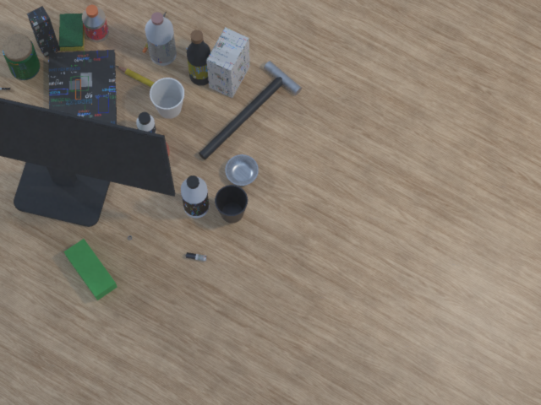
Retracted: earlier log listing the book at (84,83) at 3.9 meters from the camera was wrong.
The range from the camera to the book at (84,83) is 3.57 meters.
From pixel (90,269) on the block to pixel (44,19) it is 0.63 meters.
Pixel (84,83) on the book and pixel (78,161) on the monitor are 0.37 meters apart.
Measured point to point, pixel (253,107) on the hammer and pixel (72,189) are 0.5 meters apart.
